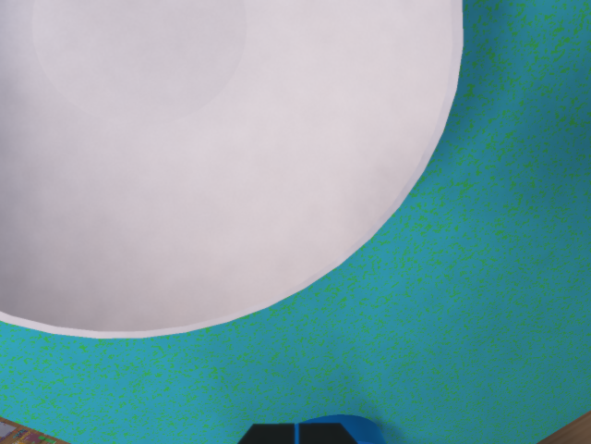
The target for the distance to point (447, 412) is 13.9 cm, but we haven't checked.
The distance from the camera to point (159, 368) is 30.3 cm.
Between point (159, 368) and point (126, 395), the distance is 2.1 cm.
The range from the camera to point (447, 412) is 40.5 cm.
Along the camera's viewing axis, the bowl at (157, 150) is 22.5 cm out.
